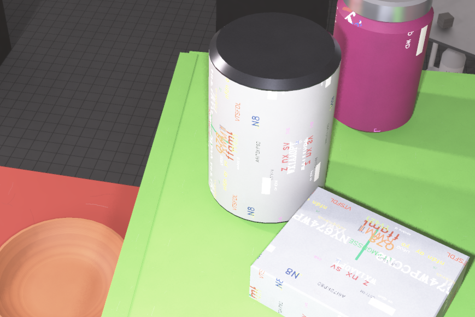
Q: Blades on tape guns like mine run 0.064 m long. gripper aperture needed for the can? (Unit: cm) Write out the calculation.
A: Distance ≈ 44.4 cm
Edges: (209, 117), (333, 118)
Span in the image = √((333 − 209)² + (118 − 117)²) = 124 px
Focal length ≈ 780 px
Physical span = distance × span in the image / focal length = 44.4 × 124 / 780 = 7.1 cm
